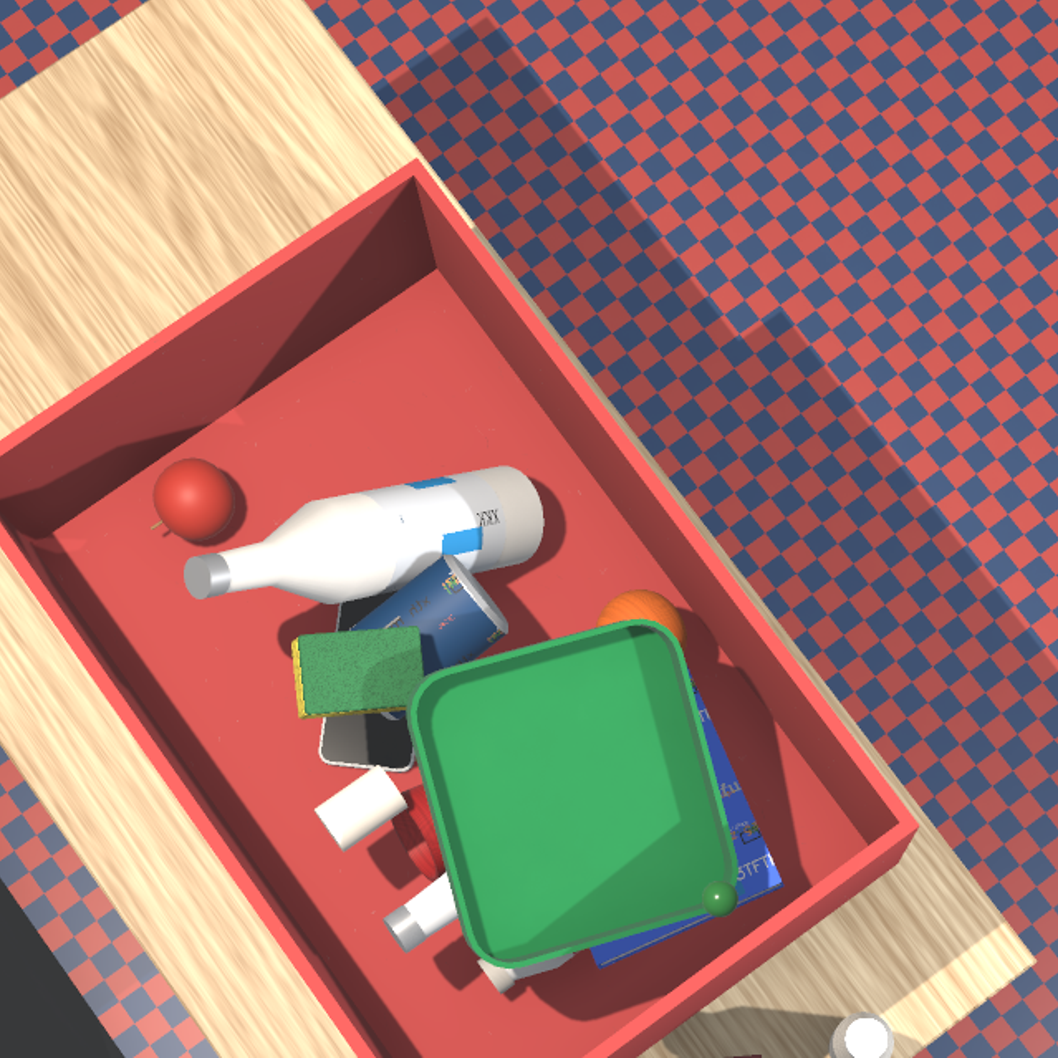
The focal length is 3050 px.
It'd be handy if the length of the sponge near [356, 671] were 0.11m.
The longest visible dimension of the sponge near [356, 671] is 0.09m.
